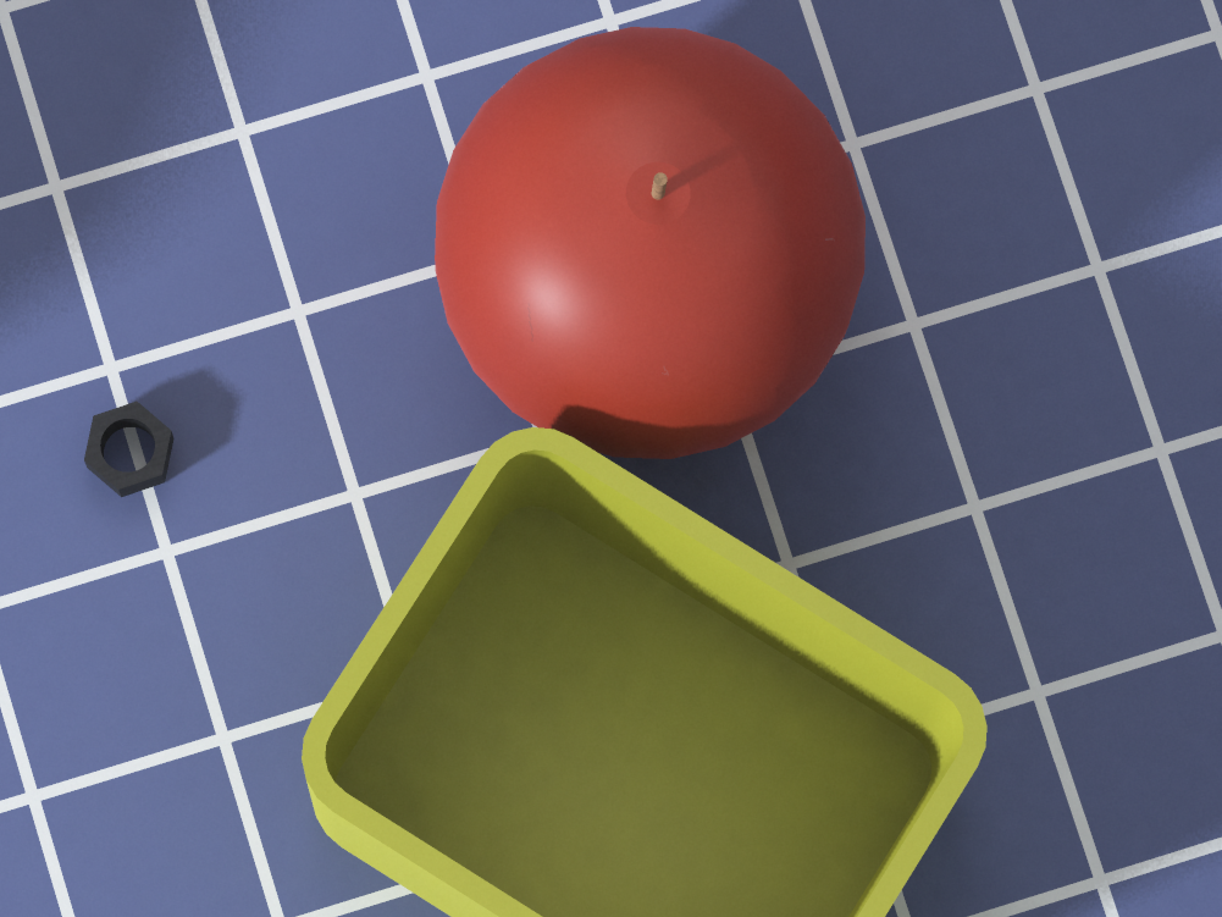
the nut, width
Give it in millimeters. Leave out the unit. 18
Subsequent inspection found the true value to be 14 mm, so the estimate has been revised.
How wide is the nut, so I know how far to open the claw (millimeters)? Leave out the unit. 14
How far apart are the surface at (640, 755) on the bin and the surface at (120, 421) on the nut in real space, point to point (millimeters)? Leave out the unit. 96
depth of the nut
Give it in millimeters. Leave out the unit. 694
